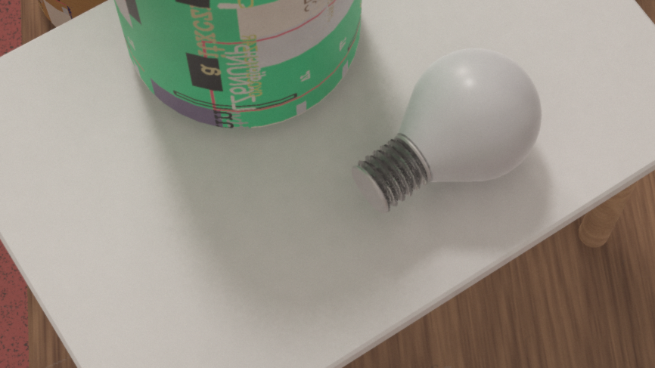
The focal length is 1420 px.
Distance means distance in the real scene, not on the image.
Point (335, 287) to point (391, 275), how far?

1.7 centimetres.

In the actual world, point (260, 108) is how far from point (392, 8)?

6.2 centimetres.

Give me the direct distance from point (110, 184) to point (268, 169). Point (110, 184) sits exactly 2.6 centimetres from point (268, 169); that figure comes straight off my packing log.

2.6 centimetres.

